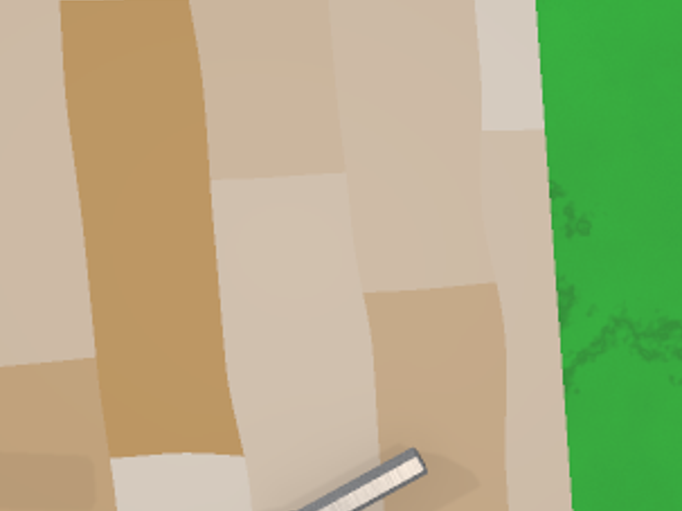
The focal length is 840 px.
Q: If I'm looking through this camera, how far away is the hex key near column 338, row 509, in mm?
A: 237
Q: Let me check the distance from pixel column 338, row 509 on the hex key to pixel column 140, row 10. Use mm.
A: 152
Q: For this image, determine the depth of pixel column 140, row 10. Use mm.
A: 253
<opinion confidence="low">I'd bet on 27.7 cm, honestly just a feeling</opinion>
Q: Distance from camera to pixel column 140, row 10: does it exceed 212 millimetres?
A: yes
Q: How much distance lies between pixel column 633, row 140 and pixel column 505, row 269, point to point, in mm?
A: 53
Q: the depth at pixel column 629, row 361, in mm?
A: 239
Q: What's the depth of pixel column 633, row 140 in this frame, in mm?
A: 240
